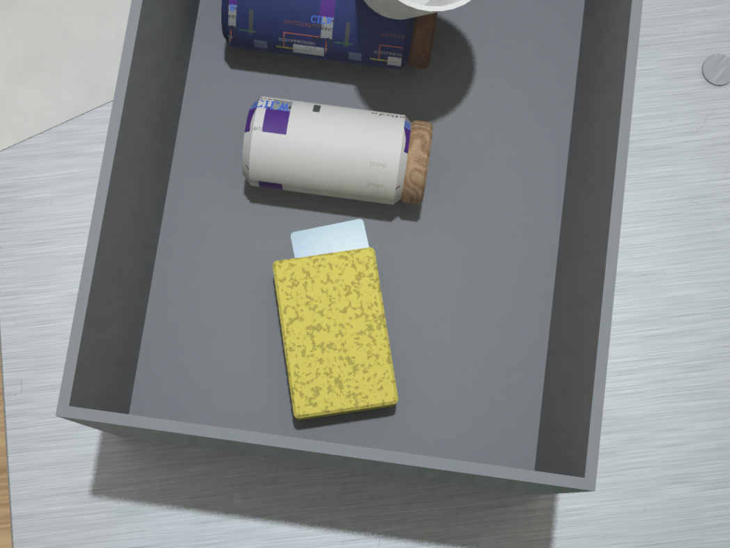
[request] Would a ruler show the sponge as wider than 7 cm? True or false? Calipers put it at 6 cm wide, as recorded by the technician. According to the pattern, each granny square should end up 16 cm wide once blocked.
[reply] False
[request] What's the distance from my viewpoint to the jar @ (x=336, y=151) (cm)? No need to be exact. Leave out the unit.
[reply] 63
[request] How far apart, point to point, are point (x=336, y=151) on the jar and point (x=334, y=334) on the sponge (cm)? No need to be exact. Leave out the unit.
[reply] 10
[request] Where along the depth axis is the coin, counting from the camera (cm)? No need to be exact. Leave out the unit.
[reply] 70
